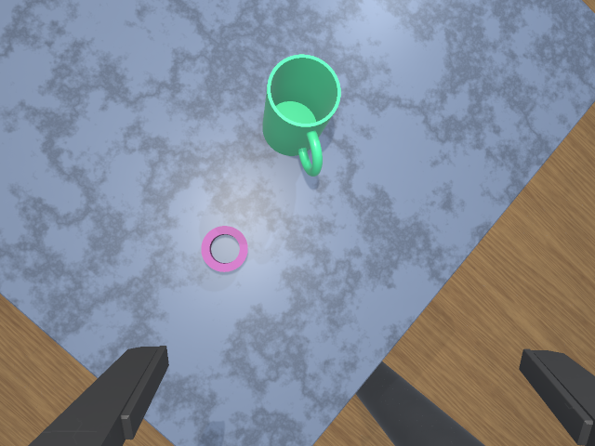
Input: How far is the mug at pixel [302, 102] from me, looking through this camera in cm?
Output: Along the camera's viewing axis, the mug at pixel [302, 102] is 45.5 centimeters out.
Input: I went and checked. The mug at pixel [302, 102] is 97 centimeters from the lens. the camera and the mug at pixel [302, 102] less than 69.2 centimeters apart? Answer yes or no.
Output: No
